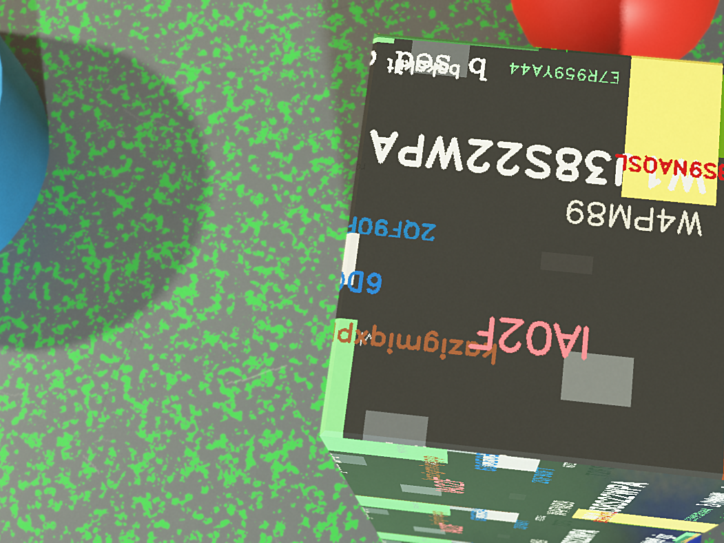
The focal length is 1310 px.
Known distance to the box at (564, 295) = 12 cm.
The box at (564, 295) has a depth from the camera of 12 cm.
